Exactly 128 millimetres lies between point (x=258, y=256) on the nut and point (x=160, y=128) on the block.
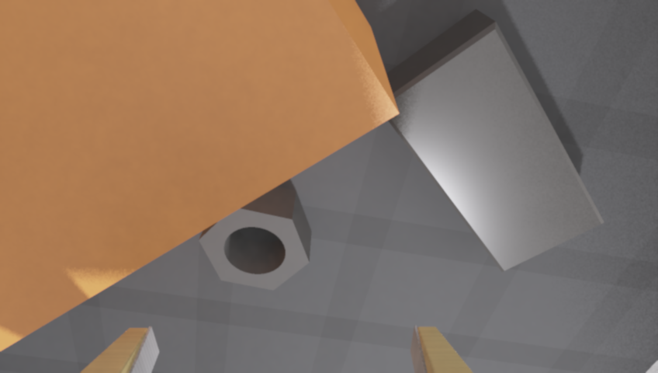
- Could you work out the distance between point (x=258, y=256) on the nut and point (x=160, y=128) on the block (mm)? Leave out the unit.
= 128
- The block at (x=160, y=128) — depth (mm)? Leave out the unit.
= 94
